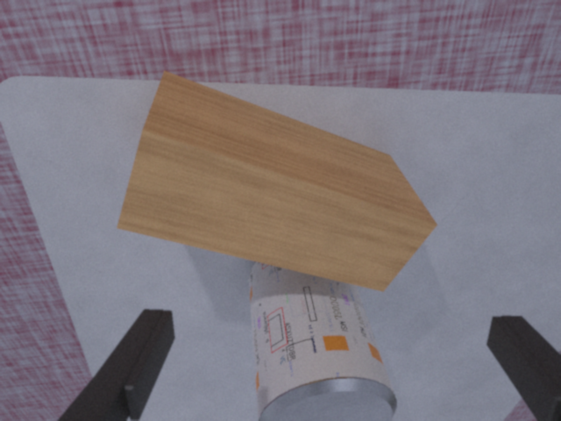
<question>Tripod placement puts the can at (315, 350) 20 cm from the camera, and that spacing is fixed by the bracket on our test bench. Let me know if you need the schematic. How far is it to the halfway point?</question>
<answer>It works out to 10 cm.</answer>
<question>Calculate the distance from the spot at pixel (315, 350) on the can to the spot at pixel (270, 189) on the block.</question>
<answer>I get 8.8 cm.</answer>
